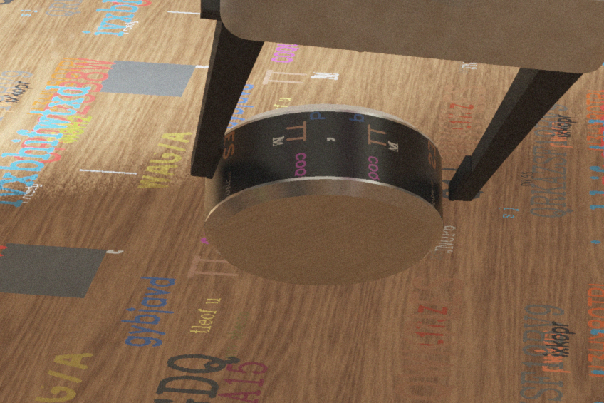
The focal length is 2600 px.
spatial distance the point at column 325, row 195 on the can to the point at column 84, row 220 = 469 mm
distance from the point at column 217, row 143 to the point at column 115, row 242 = 436 mm
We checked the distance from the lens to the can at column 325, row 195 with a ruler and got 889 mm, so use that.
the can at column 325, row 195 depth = 889 mm
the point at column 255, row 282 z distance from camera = 1269 mm
